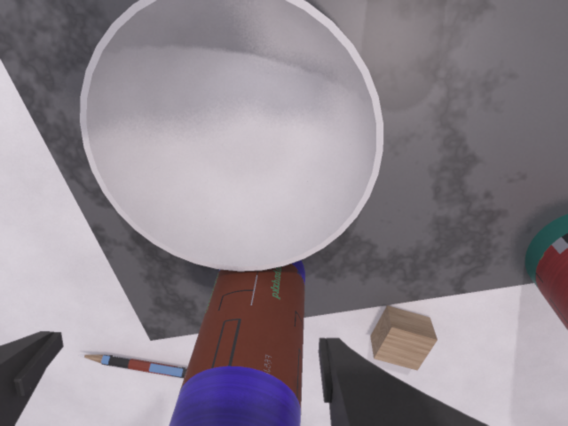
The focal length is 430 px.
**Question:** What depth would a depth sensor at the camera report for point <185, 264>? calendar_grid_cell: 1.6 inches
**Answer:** 11.3 inches

